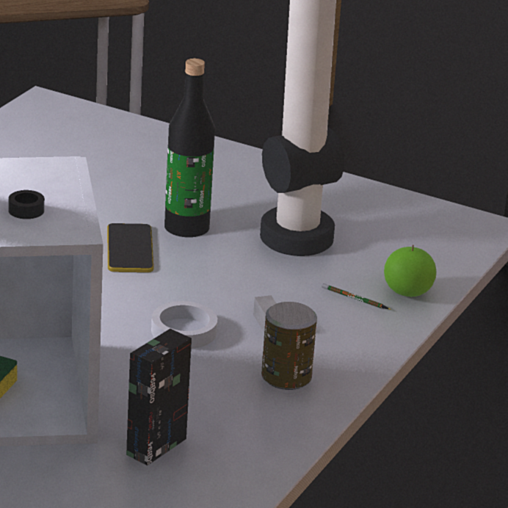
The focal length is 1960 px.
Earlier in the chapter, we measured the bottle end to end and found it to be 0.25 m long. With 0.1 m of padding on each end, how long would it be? 0.45 m.
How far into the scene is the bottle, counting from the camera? 2.59 m.
